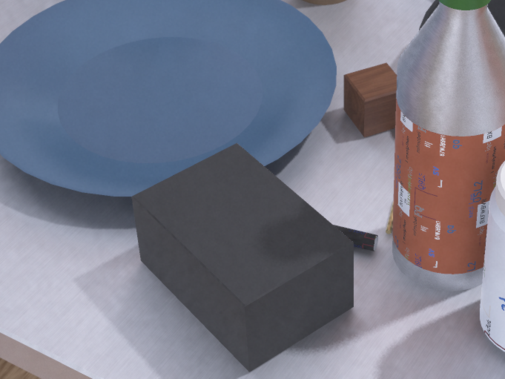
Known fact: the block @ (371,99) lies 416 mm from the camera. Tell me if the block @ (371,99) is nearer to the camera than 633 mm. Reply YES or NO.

YES

